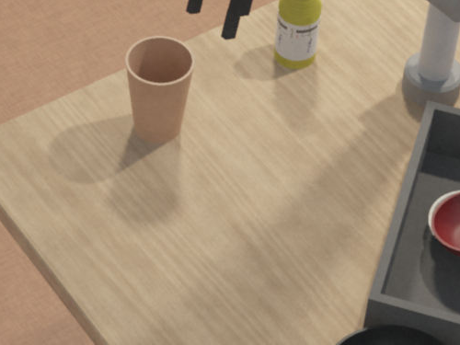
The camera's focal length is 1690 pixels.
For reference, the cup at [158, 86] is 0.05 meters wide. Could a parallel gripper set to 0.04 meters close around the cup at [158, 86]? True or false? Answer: False.
